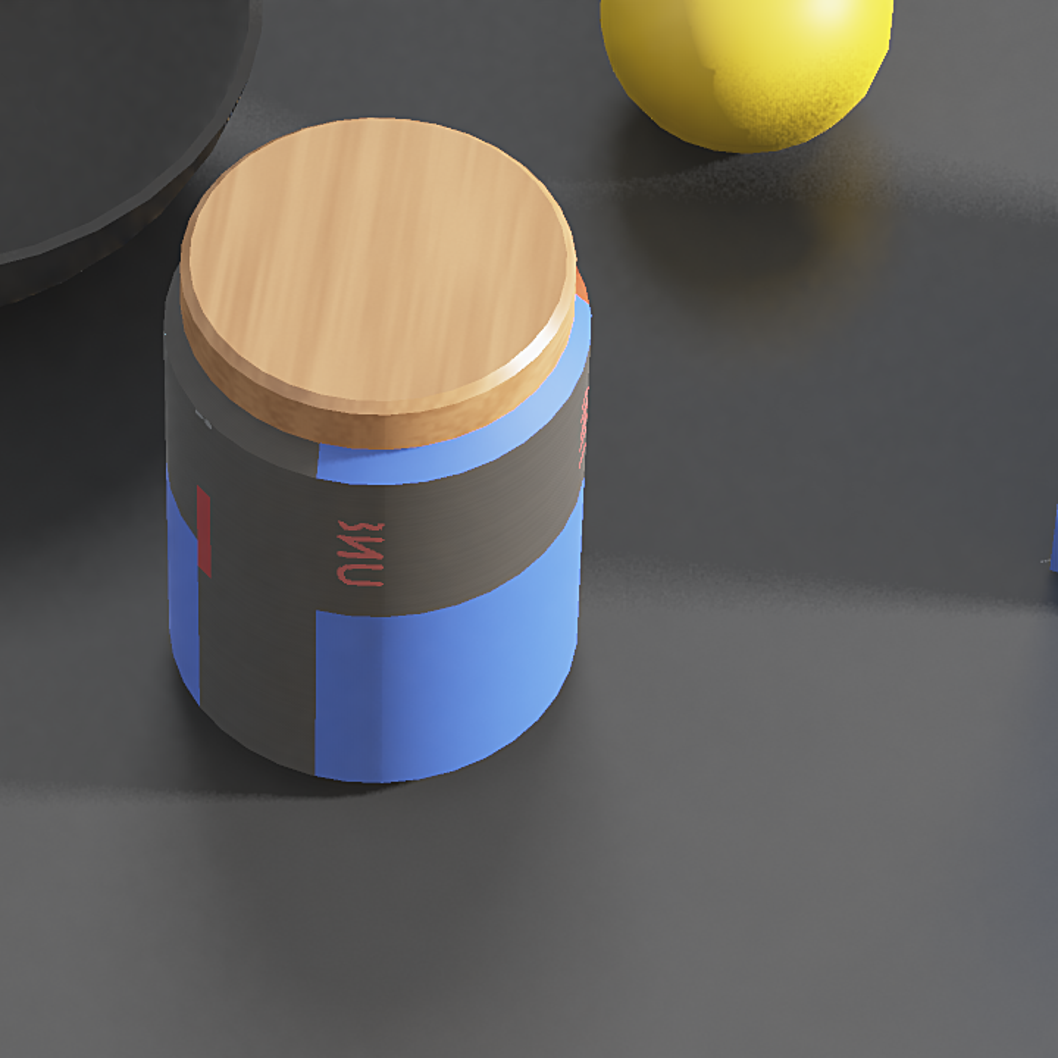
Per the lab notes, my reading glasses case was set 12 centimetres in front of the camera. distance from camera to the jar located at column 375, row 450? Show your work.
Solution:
Actual size ≈ 14.5 cm
Opposite edges: (376, 118), (376, 782)
Size in pixels = 782 - 118 = 664 px
Focal length ≈ 7890 px
Distance from the camera = focal length · actual size / size in pixels = 7890 · 14.5 / 664 = 172.3 cm
